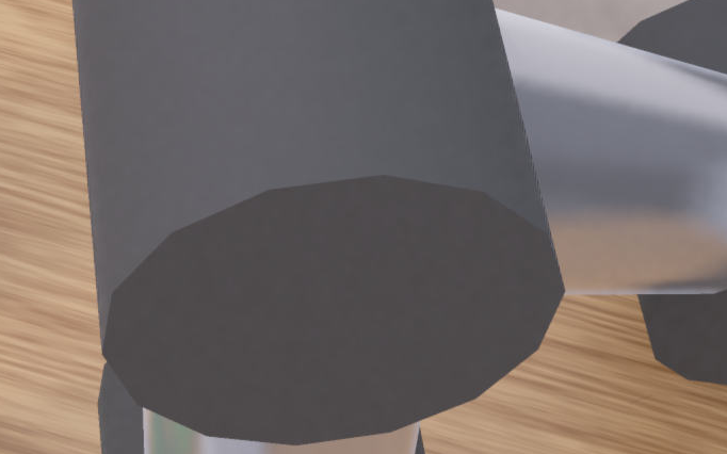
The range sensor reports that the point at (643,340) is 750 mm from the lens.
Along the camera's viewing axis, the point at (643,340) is 750 mm out.
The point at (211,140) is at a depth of 373 mm.
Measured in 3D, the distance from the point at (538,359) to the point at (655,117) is 243 mm.
